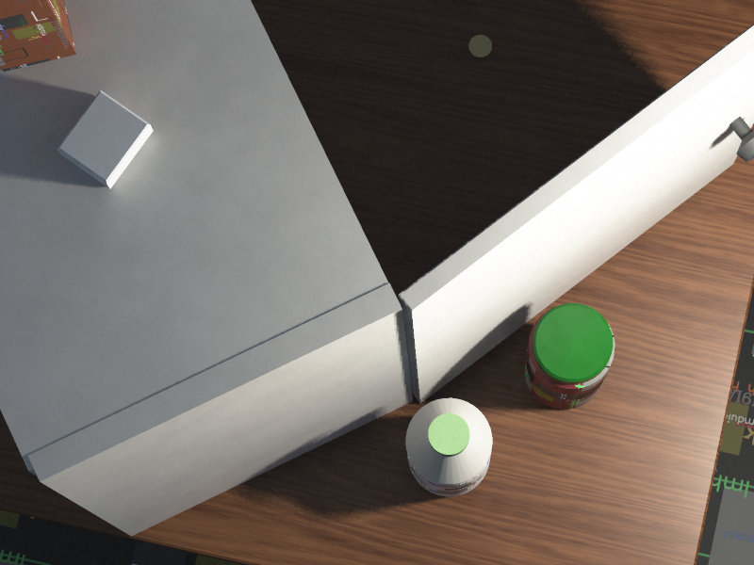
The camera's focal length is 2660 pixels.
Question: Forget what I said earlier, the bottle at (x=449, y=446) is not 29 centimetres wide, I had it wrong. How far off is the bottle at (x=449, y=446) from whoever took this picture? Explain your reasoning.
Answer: Actual span: about 6.2 cm
Edge pixels: (406, 447), (491, 447)
Span in the image = 491 - 406 = 85 px
Distance = focal length * actual span / span in the image = 2660 * 6.2 / 85 = 194.0 cm
